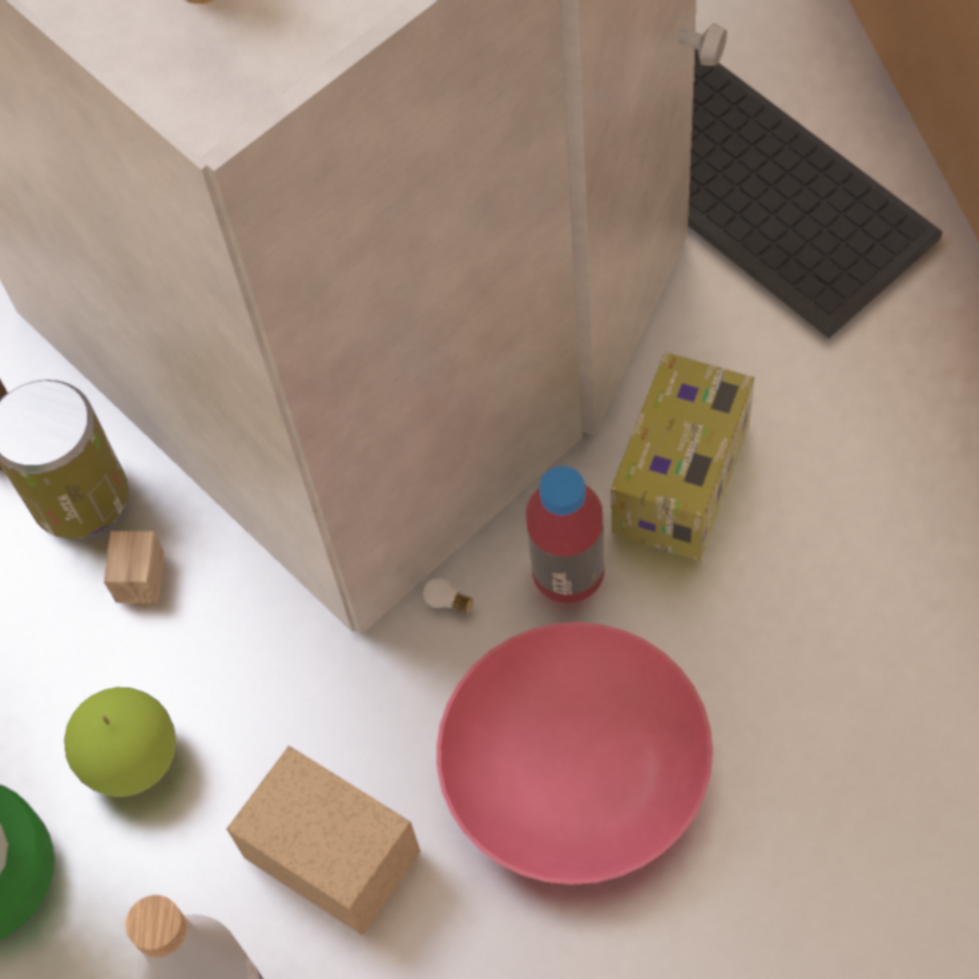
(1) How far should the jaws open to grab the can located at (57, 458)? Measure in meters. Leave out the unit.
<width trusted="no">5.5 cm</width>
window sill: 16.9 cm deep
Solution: 0.072
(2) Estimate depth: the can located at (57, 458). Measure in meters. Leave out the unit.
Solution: 1.306
